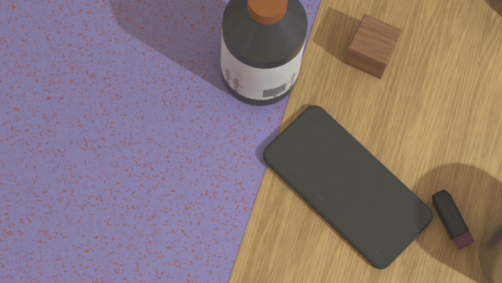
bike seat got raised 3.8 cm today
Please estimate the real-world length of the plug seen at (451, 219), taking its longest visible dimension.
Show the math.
Depth ≈ 93.0 cm
Opposite edges: (437, 191), (465, 246)
Size in the image = √((465 - 437)² + (246 - 191)²) = 62 px
Focal length ≈ 1130 px
Actual size = depth × size in the image / focal length = 93.0 × 62 / 1130 = 5.1 cm
